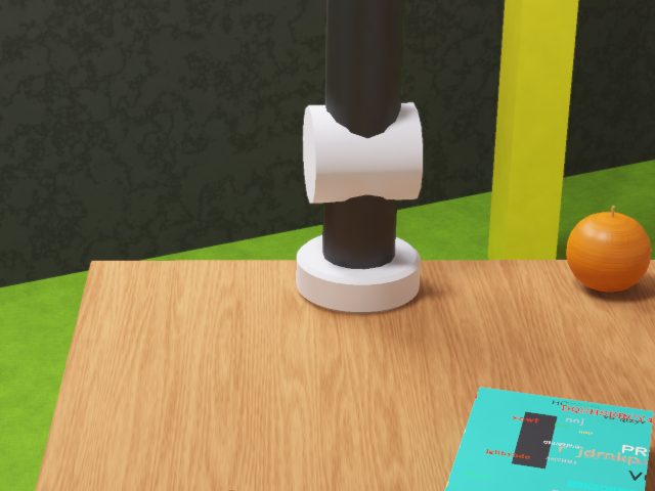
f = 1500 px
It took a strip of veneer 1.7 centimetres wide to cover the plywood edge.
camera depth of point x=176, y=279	139.8 centimetres
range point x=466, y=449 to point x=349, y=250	30.8 centimetres
